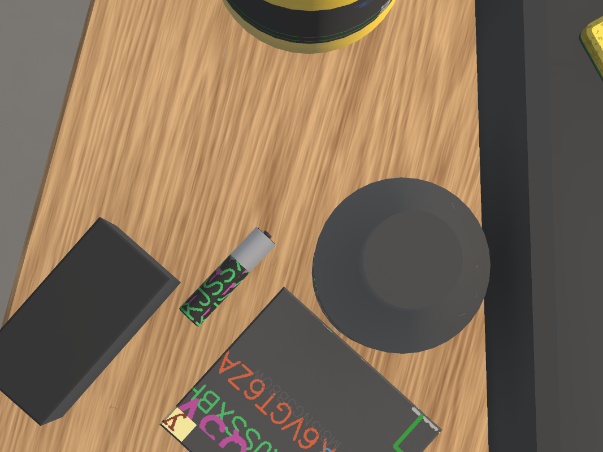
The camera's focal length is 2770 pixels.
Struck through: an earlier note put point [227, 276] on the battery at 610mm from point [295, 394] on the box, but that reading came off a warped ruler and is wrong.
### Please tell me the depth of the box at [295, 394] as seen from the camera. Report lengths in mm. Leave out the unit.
1054

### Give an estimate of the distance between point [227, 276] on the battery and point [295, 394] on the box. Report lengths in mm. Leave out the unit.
54

